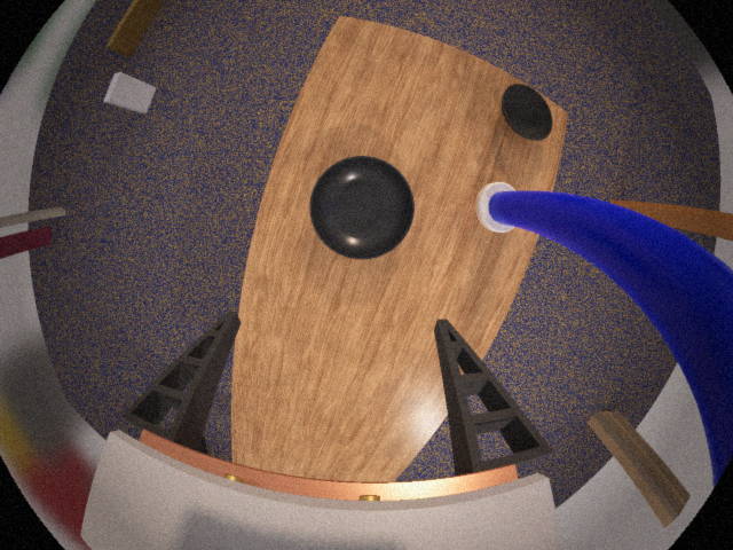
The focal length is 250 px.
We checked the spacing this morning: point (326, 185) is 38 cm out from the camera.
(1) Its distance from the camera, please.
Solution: 38 cm
